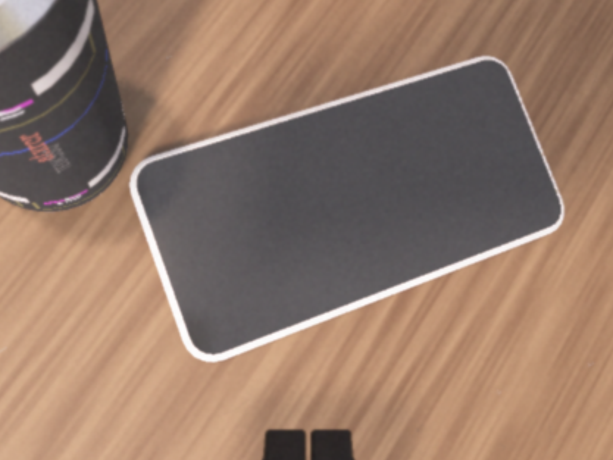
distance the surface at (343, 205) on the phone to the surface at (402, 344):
5.7 centimeters.
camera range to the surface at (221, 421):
23.5 centimeters.
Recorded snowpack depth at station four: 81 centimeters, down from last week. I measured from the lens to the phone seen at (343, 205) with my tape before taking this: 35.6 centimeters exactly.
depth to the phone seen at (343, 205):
35.6 centimeters.
